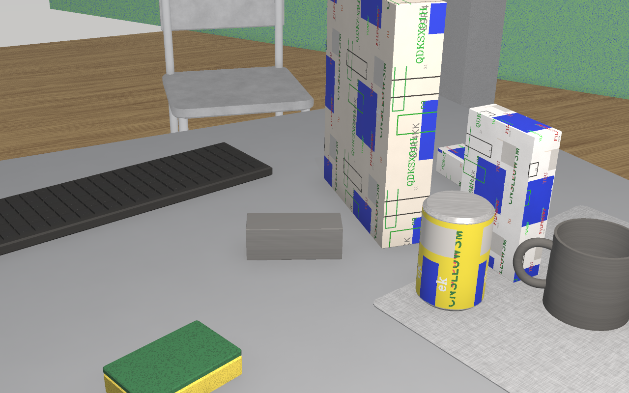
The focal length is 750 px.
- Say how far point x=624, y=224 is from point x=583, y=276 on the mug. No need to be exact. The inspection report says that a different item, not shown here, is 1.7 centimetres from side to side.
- about 28 centimetres
